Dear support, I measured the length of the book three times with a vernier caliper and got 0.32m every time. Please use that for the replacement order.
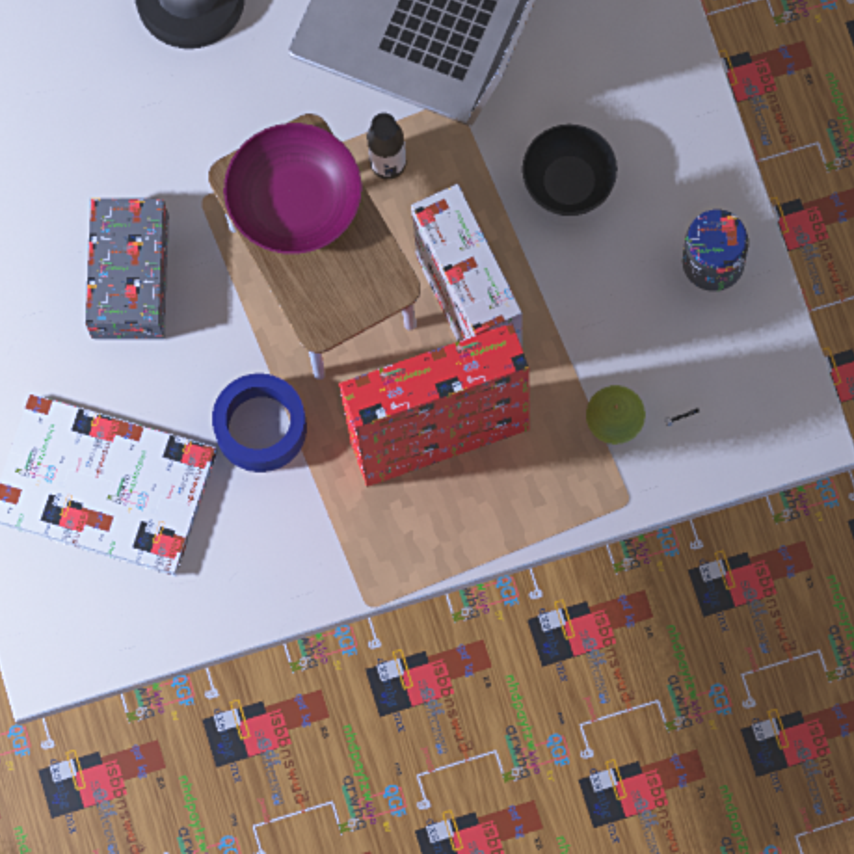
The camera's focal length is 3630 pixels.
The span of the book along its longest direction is 0.32m.
